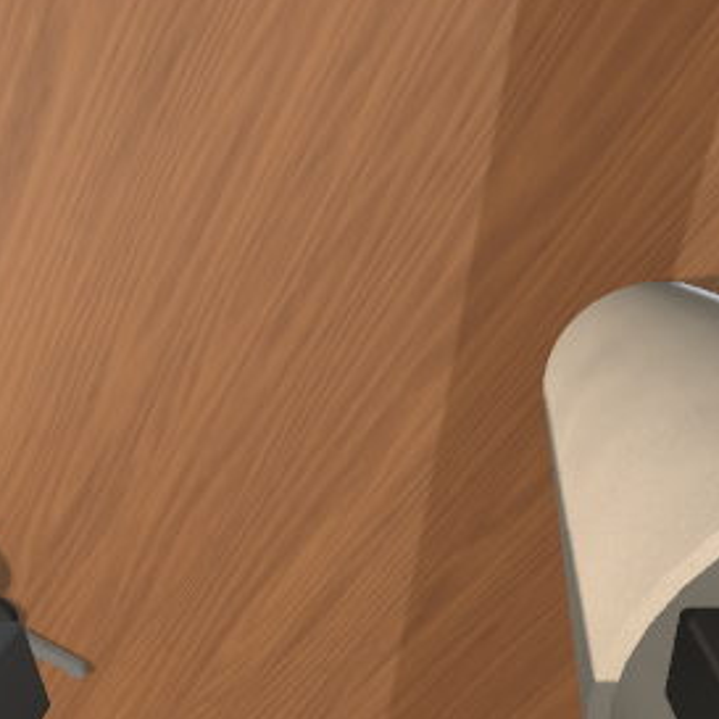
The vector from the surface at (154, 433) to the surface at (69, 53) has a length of 99 millimeters.
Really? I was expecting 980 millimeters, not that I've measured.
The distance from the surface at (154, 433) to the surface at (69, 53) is 99 millimeters.
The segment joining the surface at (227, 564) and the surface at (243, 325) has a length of 85 millimeters.
